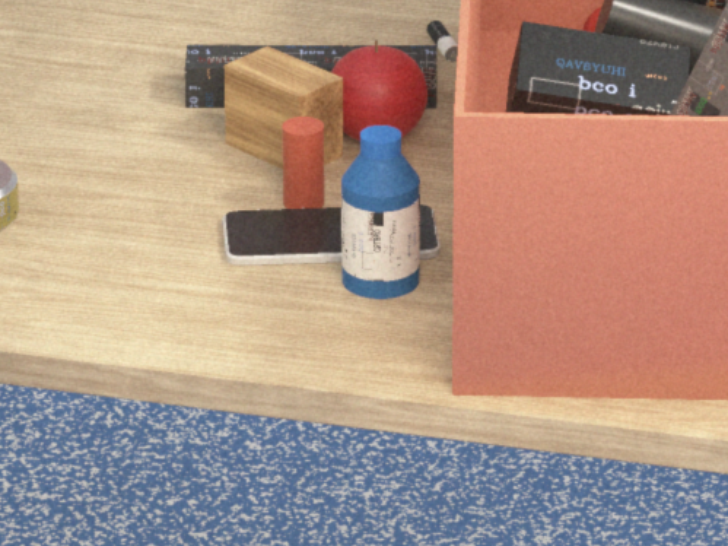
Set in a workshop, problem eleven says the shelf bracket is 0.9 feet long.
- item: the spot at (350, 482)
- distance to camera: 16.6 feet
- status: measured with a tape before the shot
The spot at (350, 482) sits 16.6 feet from the camera.
